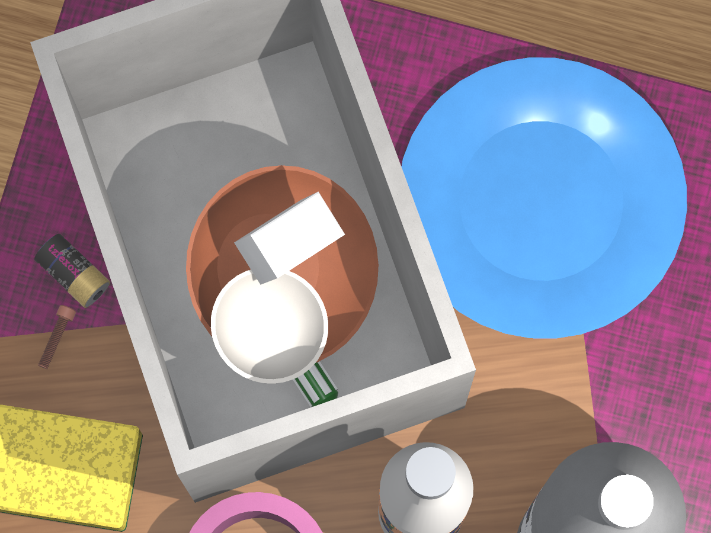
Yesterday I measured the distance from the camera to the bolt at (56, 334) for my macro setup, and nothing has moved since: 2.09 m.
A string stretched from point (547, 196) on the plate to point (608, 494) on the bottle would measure 0.48 m.
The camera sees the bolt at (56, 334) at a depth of 2.09 m.
